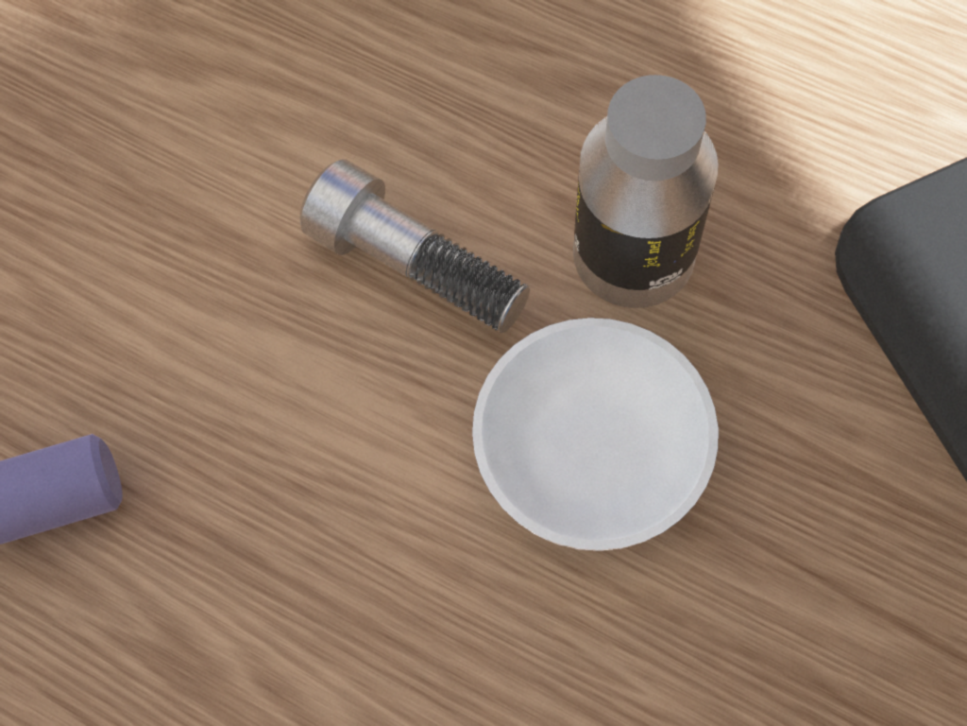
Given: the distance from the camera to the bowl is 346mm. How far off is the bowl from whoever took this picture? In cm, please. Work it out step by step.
Depth ≈ 34.6 cm (from the question)
So the depth is 34.6 cm.
